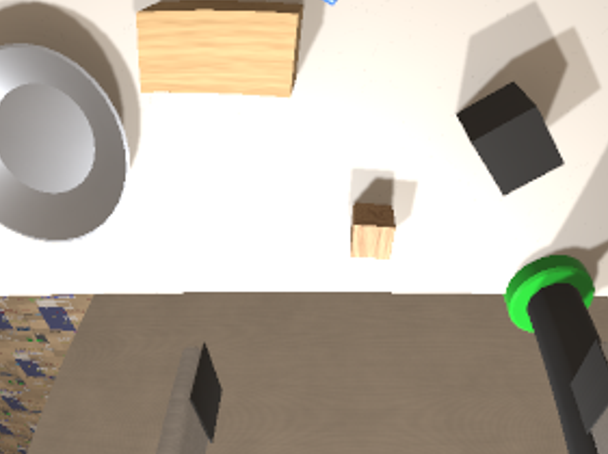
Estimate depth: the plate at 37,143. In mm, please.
347 mm.
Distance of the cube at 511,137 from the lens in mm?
275 mm.
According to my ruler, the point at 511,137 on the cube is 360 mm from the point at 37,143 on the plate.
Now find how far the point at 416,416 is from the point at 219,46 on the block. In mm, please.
549 mm.
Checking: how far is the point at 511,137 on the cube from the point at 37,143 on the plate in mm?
360 mm.
